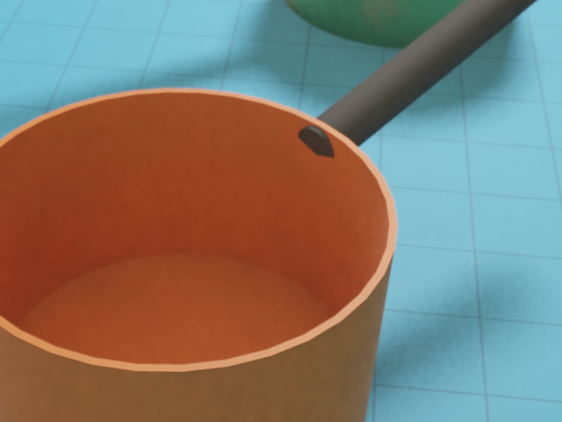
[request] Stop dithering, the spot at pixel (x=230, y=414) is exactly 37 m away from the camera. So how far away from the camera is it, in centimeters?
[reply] I think there's been a mix-up: it looks like 37.3 cm, not 37 m.
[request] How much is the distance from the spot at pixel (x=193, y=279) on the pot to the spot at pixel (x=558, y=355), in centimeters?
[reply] 17.2 cm.
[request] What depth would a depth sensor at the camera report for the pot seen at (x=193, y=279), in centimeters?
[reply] 52.5 cm.
